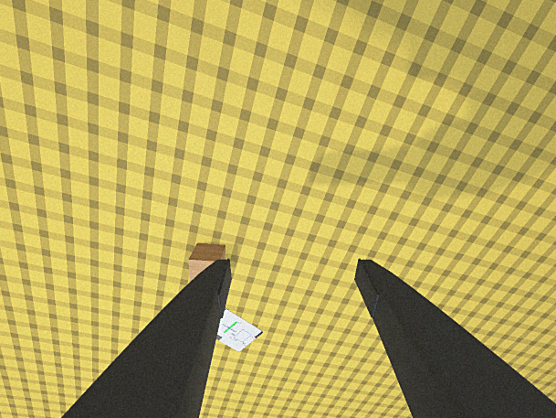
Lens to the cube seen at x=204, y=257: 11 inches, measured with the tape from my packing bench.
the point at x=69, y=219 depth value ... 11.3 inches
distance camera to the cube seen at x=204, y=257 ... 11 inches
